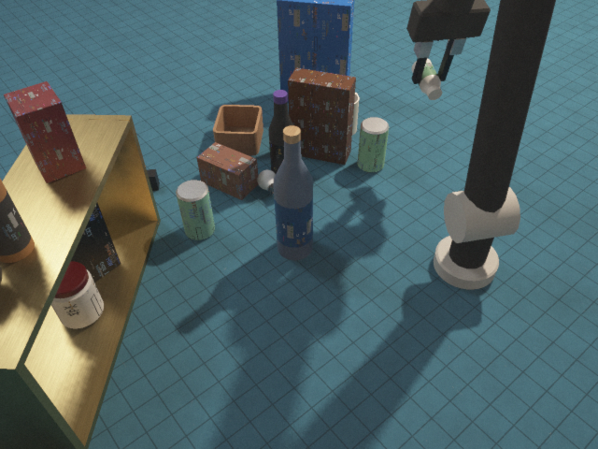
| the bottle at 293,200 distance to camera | 1.003 m |
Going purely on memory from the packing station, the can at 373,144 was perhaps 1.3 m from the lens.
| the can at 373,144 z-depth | 1.253 m |
